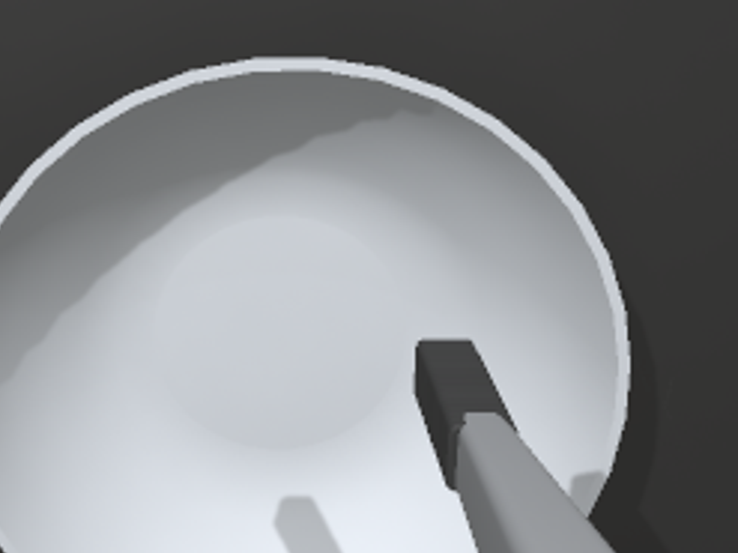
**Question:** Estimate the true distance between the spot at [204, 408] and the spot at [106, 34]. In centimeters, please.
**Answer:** roughly 11.4 cm

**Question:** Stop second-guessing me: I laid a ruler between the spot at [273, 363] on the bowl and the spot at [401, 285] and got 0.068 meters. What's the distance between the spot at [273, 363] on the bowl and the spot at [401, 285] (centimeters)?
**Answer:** 6.8 cm

